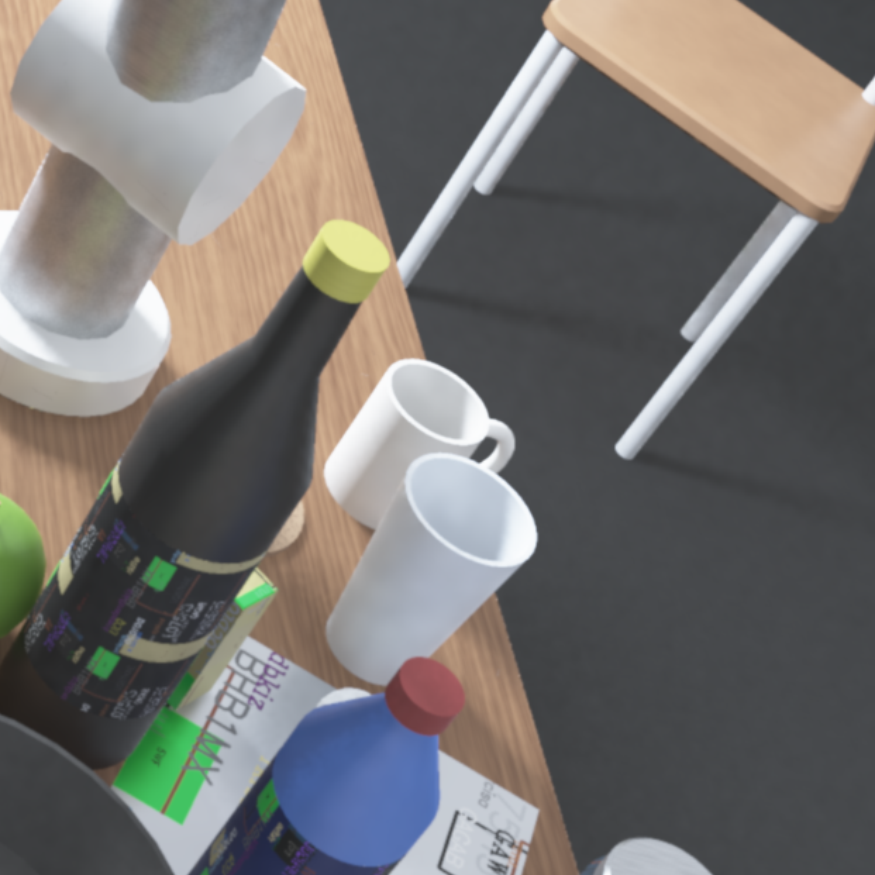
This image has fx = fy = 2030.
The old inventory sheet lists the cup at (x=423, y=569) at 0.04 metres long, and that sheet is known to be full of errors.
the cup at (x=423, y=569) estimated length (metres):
0.13
